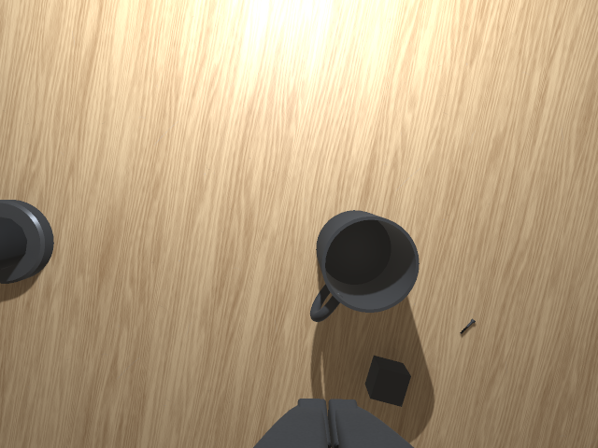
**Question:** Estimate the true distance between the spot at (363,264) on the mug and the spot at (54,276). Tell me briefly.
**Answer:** Roughly 34.4cm.

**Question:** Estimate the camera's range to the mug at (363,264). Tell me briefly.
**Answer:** I'd say 47.1cm.

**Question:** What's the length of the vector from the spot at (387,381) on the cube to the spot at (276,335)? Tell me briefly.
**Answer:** Straight line: 13cm.

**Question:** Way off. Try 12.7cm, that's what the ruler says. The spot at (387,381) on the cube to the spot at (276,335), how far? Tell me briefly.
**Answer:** 12.7cm

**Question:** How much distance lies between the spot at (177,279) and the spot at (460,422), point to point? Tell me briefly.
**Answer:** 35.6cm

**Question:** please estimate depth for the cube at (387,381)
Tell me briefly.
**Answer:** 44cm.

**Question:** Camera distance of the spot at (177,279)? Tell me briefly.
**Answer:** The camera is 46.4cm from the spot at (177,279).

